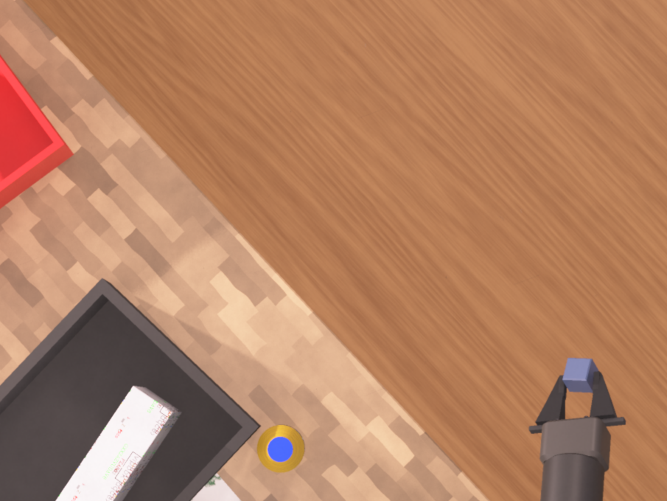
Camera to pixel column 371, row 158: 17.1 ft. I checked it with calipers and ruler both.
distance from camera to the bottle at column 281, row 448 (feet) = 13
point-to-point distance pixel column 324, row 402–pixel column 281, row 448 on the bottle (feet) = 0.7
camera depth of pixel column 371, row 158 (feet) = 17.1
